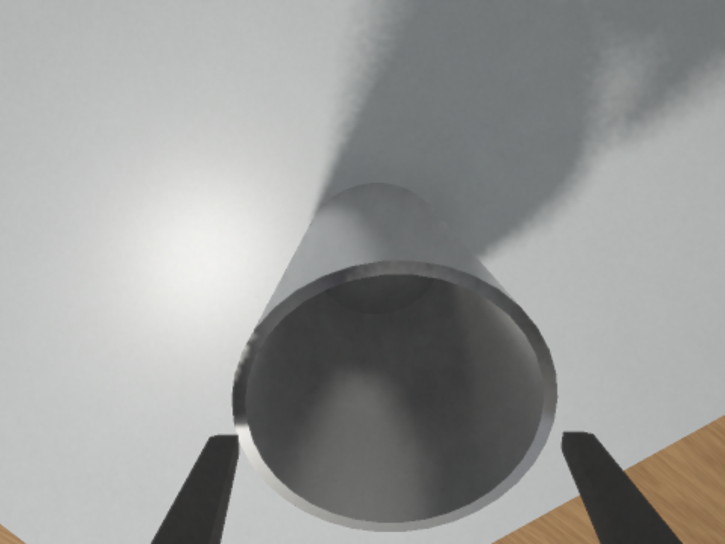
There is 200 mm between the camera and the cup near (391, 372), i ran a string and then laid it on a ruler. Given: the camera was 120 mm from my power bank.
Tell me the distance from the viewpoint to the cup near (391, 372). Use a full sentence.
The z-distance from the camera to the cup near (391, 372) is 200 mm.
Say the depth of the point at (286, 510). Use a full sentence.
The range from the camera to the point at (286, 510) is 267 mm.
